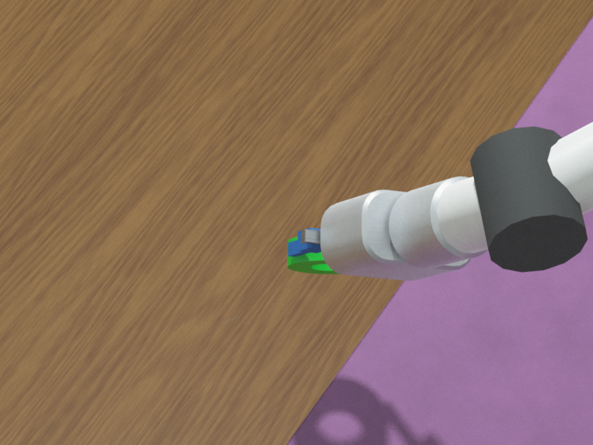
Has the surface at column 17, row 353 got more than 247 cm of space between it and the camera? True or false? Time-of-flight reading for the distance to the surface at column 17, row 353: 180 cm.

false

